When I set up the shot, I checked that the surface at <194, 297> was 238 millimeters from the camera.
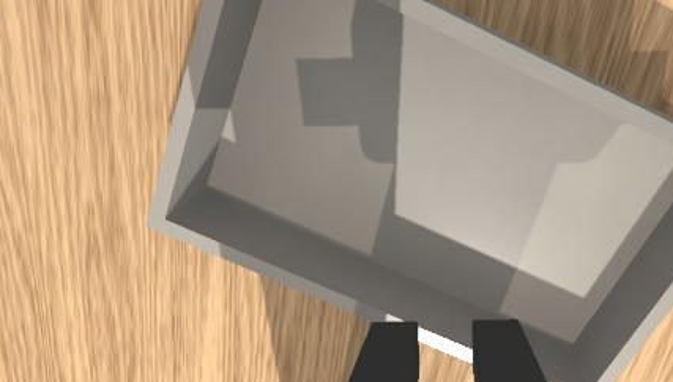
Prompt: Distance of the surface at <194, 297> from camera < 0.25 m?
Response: Yep.

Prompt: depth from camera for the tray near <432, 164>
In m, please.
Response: About 0.187 m.

